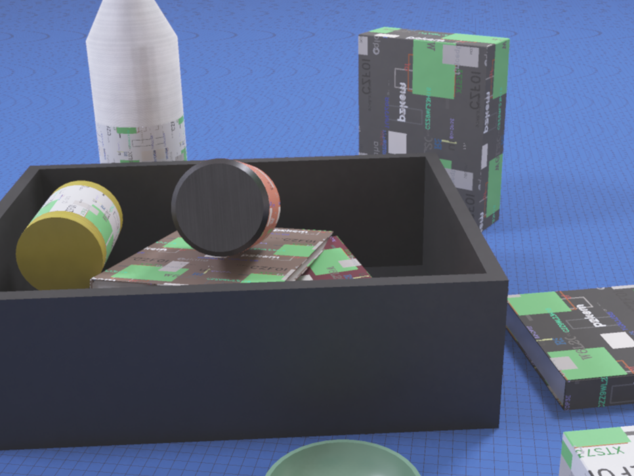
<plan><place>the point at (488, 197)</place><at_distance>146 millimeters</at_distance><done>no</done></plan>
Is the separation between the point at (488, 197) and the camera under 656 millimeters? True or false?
false

